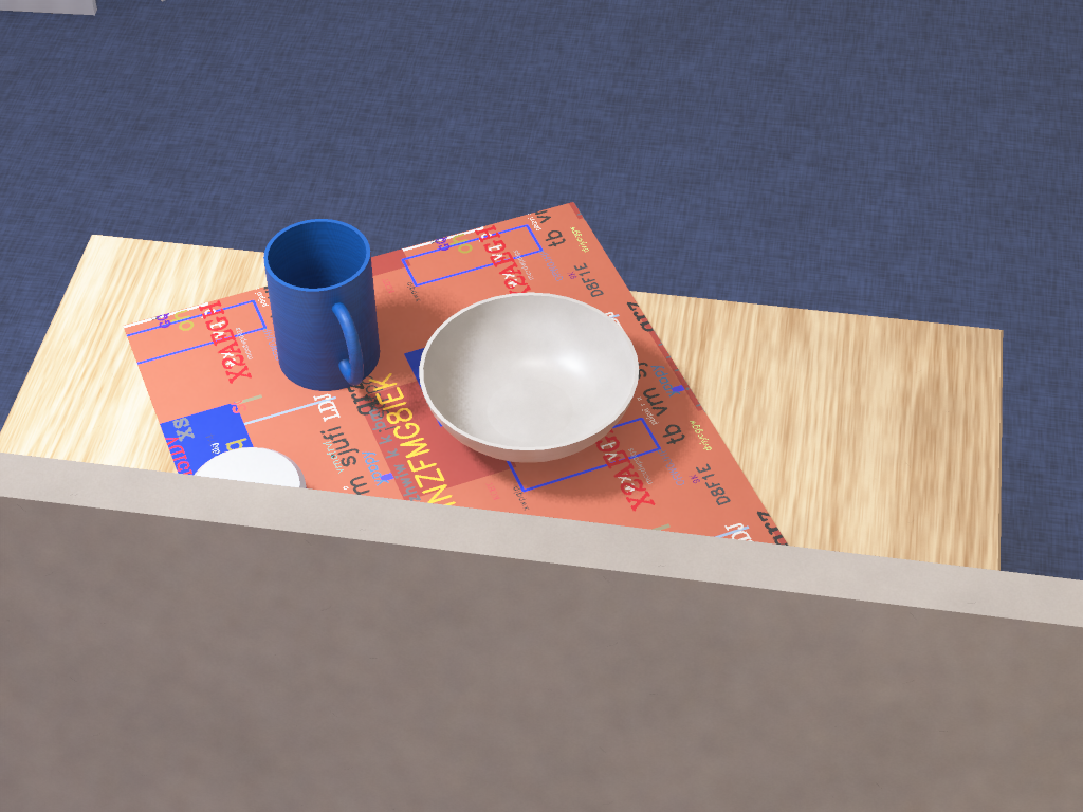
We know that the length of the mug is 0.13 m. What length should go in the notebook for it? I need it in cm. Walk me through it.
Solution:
True span = 13.0 cm (as stated)
There's nothing to calculate: the length is 13.0 cm.
